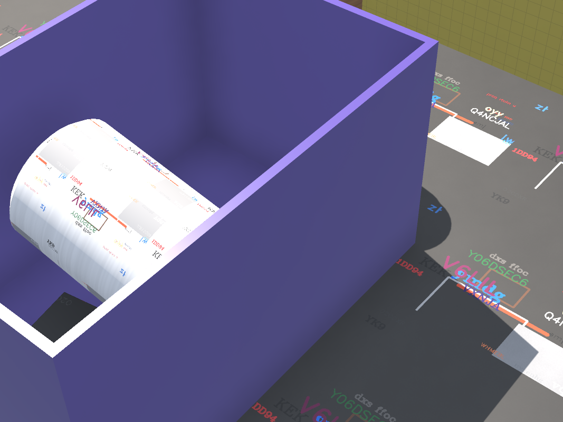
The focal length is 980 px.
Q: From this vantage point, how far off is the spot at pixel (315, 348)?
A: 63 cm.
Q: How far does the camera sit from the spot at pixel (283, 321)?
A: 58.1 cm.
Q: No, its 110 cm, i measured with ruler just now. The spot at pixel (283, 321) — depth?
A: 110 cm.
